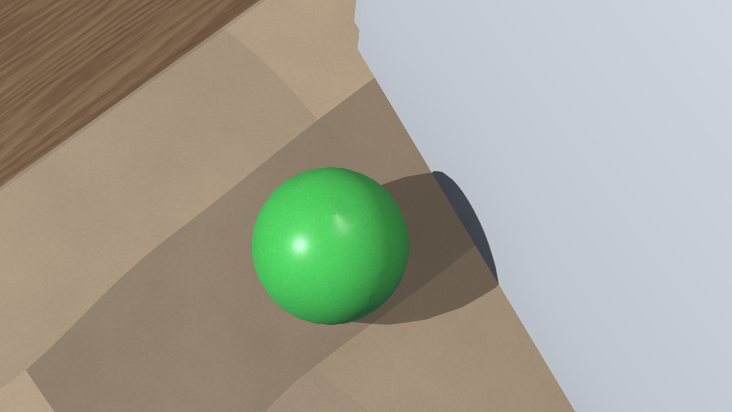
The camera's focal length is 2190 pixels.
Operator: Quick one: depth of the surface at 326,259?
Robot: Approximately 574 millimetres
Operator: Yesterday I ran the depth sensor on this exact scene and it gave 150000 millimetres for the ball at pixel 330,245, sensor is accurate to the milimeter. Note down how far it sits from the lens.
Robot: I think there's been a mix-up: it looks like 574 millimetres, not 150000 millimetres.
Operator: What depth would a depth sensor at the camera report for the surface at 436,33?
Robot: Approximately 576 millimetres
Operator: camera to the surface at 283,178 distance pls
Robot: Approximately 627 millimetres
